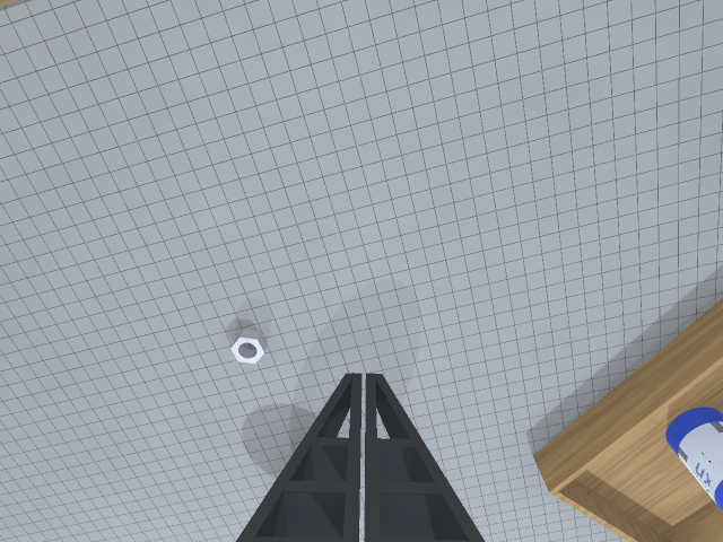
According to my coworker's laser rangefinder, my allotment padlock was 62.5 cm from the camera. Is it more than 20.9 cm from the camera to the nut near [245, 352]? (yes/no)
Yes
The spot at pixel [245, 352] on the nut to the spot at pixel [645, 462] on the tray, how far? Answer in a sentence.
The direct distance between the spot at pixel [245, 352] on the nut and the spot at pixel [645, 462] on the tray works out to 31.2 cm.
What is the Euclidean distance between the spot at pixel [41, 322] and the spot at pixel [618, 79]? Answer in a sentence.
The 3D distance between the spot at pixel [41, 322] and the spot at pixel [618, 79] comes to 37.8 cm.
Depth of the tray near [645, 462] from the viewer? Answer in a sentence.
In camera coordinates, the tray near [645, 462] has a depth of 35.8 cm.
